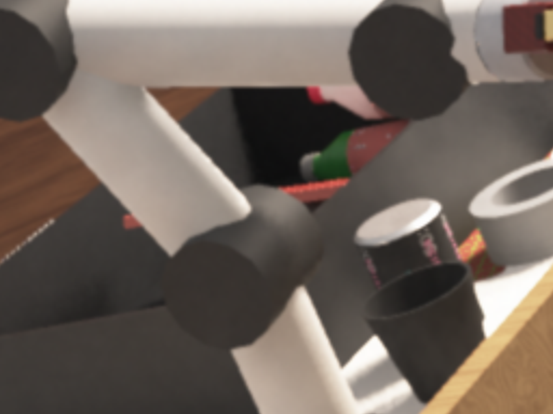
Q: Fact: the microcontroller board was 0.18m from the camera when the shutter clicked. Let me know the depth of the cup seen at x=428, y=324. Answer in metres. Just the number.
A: 1.88
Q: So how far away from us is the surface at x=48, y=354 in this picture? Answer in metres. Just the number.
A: 2.1
